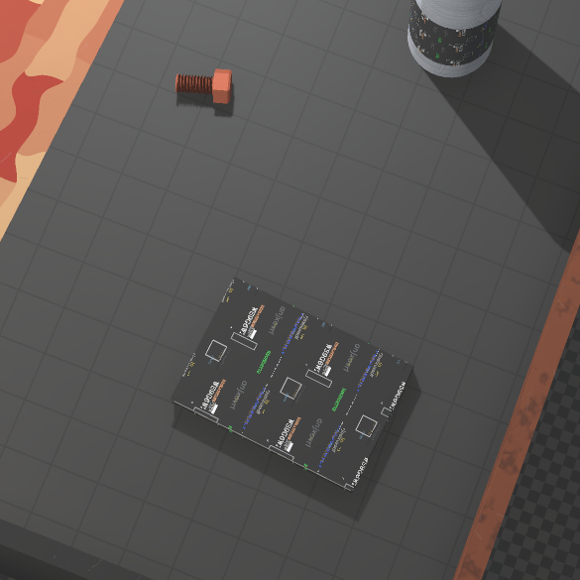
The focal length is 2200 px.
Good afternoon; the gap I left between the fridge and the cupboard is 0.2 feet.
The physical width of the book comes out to 0.4 feet.
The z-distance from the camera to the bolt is 7.3 feet.
